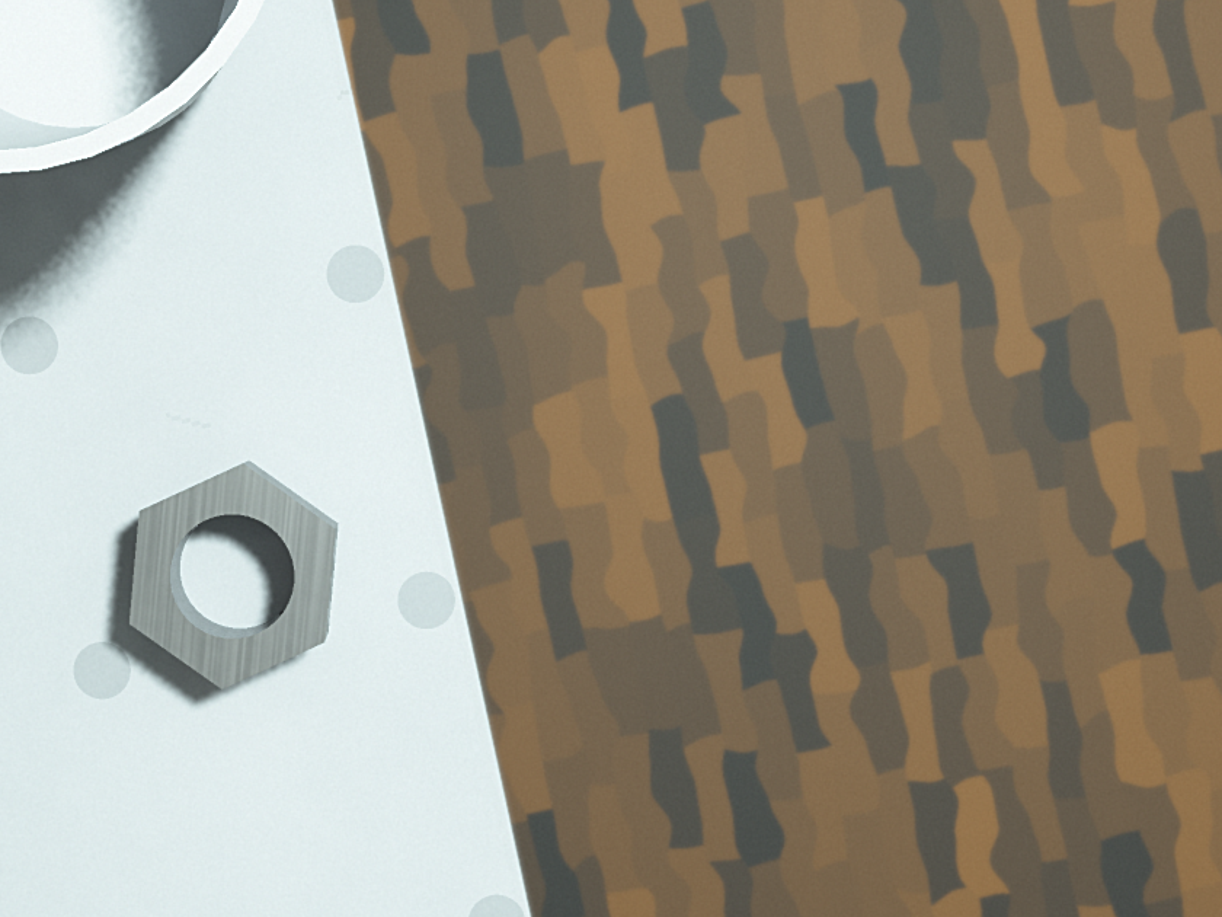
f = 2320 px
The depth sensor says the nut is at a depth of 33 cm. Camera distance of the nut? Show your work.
Distance from the camera ≈ 33.0 cm (as stated)
So the depth is 33.0 cm.
